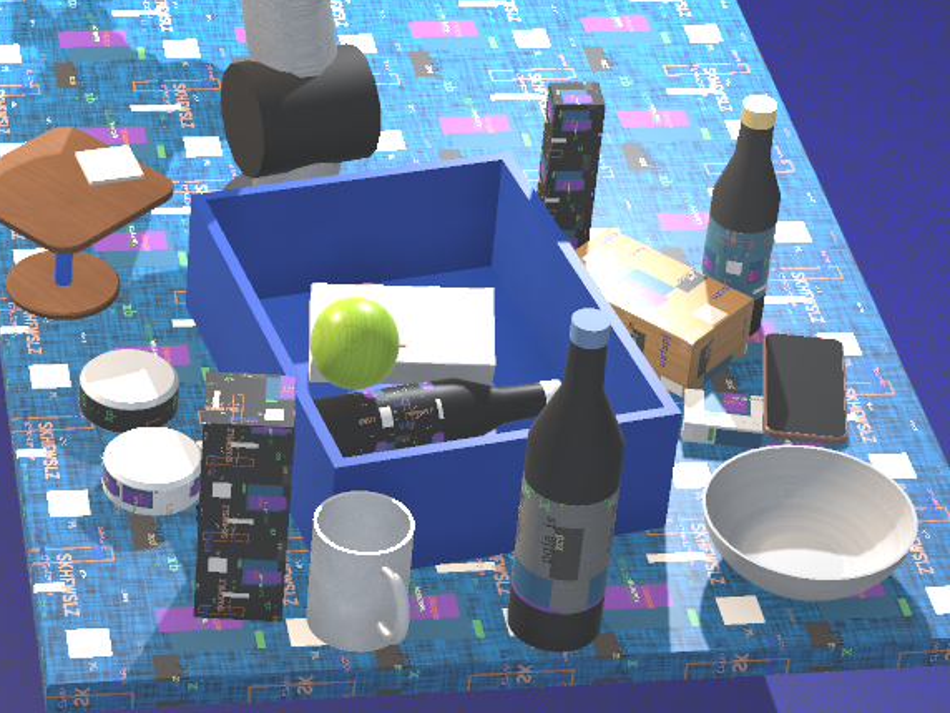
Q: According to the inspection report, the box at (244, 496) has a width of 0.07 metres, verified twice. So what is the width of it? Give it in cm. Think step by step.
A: True size = 7.0 cm (as stated)
There's nothing to calculate: the width is 7.0 cm.
